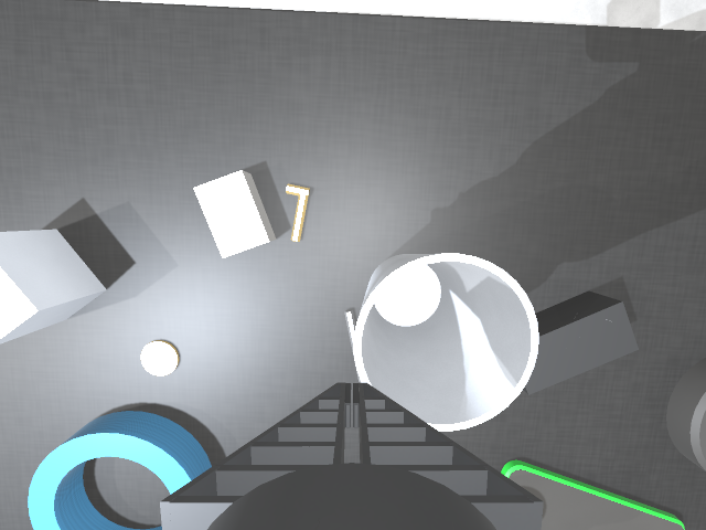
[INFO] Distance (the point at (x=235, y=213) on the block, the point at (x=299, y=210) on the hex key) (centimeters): 3.8
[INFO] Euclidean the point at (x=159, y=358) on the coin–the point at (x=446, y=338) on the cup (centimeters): 18.5
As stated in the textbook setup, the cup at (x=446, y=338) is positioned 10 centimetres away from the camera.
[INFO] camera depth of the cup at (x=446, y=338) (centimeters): 10
